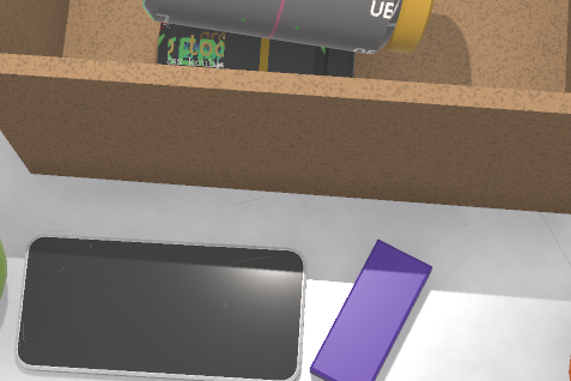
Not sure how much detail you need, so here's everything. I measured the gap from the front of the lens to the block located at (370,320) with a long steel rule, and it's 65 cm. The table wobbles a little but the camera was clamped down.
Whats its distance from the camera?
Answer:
The depth is 65 cm.
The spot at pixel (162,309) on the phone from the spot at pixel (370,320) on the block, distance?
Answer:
It comes to 9 cm.
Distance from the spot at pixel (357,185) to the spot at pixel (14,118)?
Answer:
Straight line: 15 cm.
